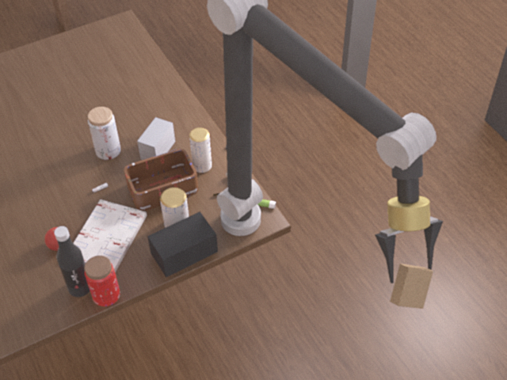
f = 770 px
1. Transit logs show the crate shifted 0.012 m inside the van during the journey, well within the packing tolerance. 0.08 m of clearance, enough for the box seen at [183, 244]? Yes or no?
no
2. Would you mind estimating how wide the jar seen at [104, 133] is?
Close to 0.07 m.
